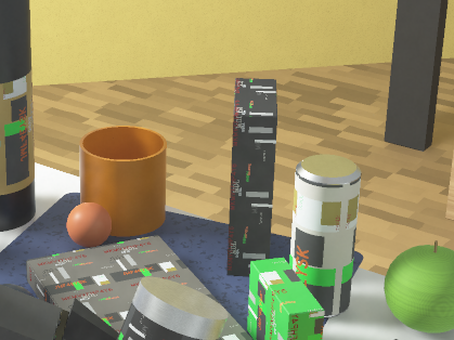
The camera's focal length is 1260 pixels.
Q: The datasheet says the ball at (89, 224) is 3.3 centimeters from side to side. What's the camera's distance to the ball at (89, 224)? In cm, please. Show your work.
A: Actual size = 3.3 cm, as given
Endpoints: (67, 225), (111, 225)
Size in the image = 111 - 67 = 44 px
Depth = focal length * actual size / size in the image = 1260 * 3.3 / 44 = 94.5 cm
